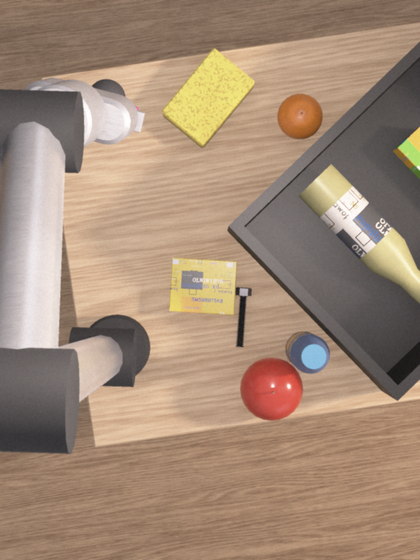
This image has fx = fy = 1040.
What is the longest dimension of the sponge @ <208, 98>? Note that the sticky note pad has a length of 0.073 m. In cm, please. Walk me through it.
Depth ≈ 136.7 cm
Endpoints: (181, 130), (235, 65)
Size in the image = √((235 − 181)² + (130 − 65)²) = 85 px
Real size = depth × size in the image / focal length = 136.7 × 85 / 1040 = 11.2 cm
